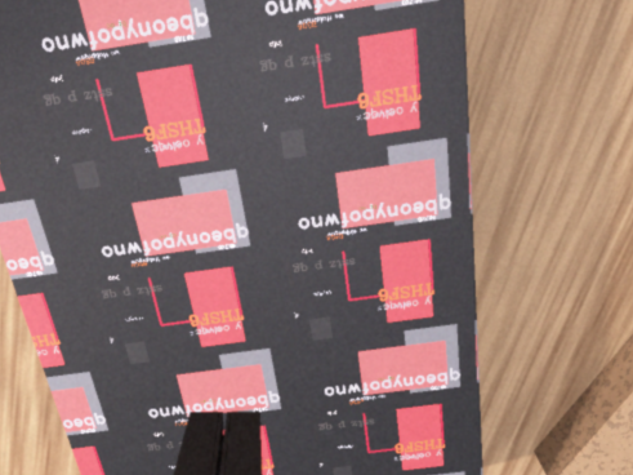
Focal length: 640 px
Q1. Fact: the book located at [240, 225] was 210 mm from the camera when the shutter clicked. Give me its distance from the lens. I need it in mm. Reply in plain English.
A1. 210 mm from the camera.

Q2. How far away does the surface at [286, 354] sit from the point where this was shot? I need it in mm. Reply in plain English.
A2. That's 229 mm.

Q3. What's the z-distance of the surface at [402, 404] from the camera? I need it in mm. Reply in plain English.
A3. Depth: 238 mm.

